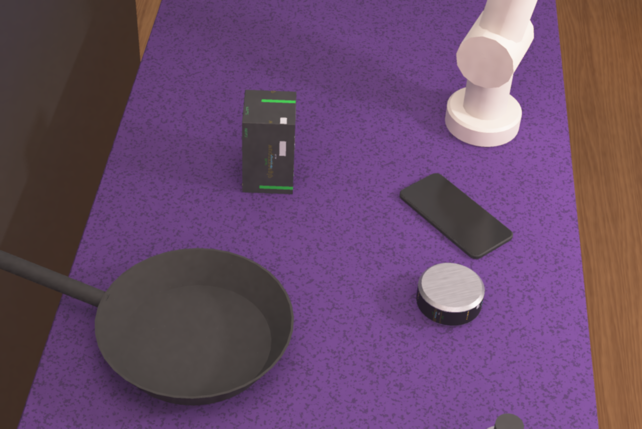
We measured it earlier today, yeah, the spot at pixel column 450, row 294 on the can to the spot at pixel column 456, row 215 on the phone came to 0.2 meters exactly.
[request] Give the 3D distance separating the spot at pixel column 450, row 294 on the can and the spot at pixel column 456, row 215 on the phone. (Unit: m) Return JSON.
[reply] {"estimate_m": 0.2}
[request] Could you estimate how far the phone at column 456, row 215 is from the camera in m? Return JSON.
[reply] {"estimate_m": 1.8}
